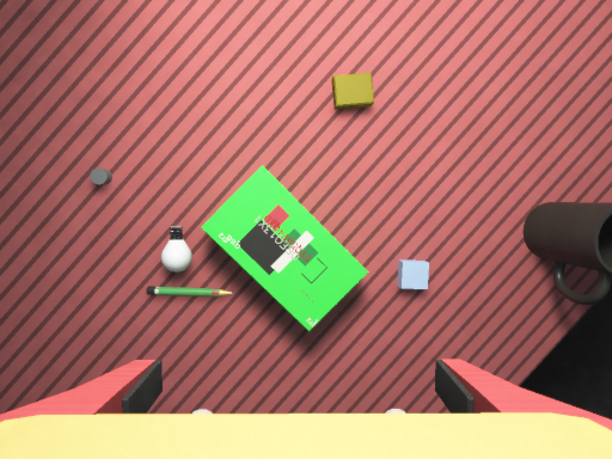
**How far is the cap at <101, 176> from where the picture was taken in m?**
0.4m.

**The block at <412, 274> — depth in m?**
0.429m.

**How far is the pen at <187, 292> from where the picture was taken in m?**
0.42m.

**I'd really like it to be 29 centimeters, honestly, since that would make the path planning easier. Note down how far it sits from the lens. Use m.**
0.42m.

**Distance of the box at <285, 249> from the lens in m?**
0.379m.

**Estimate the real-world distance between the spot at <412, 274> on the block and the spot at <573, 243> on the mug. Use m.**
0.151m.

